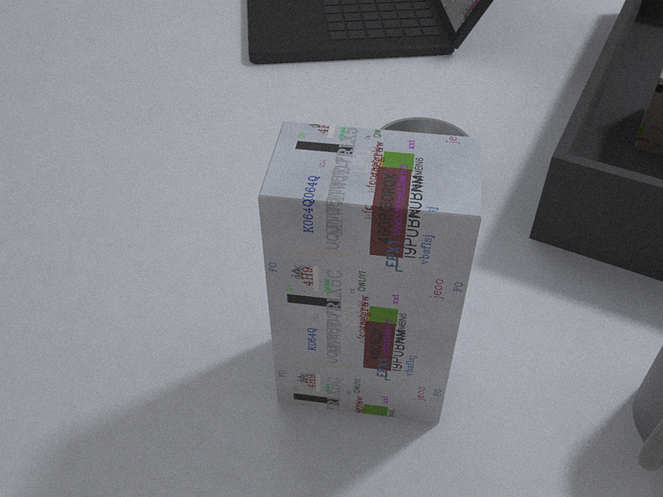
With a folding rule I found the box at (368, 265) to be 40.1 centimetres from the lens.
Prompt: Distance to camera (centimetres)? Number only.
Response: 40.1

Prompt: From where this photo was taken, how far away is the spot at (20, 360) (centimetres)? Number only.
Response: 54.7

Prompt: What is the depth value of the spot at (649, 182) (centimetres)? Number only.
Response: 55.5

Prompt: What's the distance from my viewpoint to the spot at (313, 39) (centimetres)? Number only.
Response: 87.9

